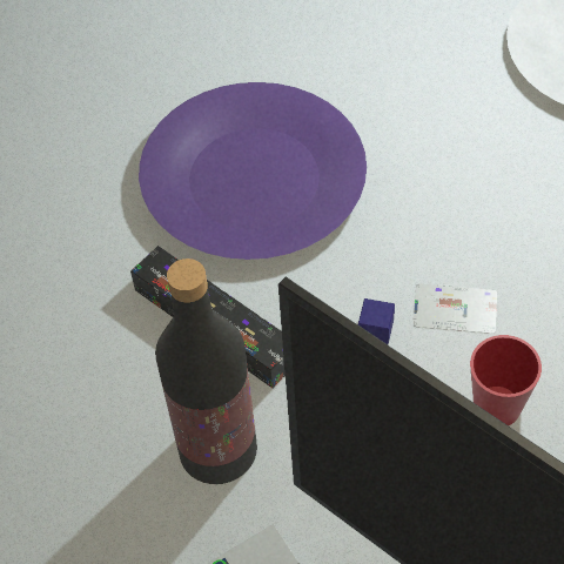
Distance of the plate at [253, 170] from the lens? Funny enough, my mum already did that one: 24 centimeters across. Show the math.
True span ≈ 24.0 cm, as given
Opposite edges: (139, 170), (366, 170)
Span in the image = 366 - 139 = 227 px
Focal length ≈ 1270 px
Distance from the camera = focal length * true span / span in the image = 1270 * 24.0 / 227 = 134.3 cm
